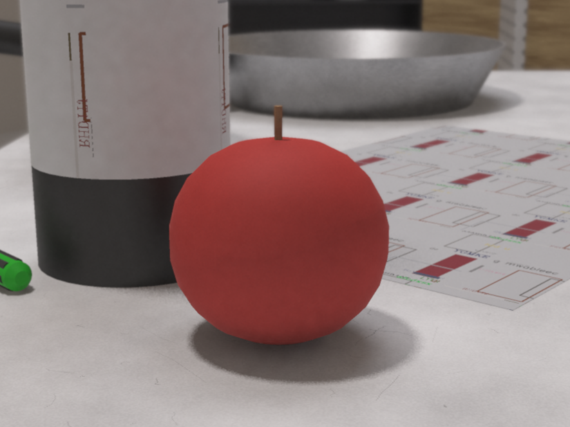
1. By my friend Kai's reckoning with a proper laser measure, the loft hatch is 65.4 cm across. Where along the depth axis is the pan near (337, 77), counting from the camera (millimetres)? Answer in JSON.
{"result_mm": 696}
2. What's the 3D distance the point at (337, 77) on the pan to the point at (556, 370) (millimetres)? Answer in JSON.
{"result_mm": 426}
